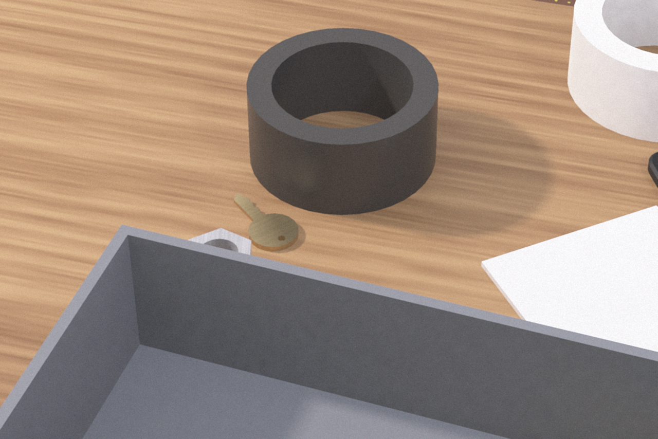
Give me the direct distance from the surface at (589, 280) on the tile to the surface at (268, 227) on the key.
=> 16.9 cm.
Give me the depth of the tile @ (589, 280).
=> 93.2 cm.
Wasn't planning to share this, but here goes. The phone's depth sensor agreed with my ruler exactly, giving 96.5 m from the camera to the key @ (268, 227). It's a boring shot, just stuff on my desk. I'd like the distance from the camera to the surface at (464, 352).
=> 82.7 cm.
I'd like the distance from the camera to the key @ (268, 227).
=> It looks closer to 96.5 cm, so I'd double-check that 96.5 m.
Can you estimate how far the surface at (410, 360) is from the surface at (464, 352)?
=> 2.9 cm.
